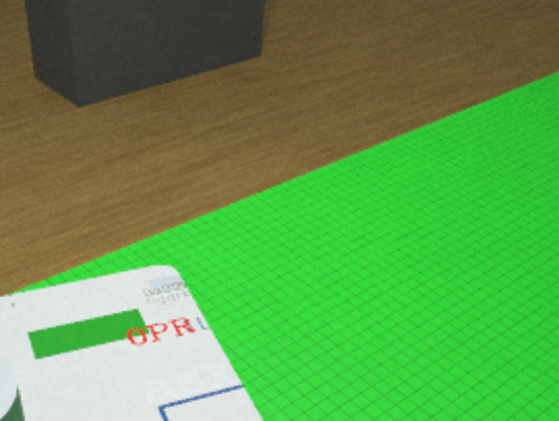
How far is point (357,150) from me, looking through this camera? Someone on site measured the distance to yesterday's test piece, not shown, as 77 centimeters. 205.5 centimeters
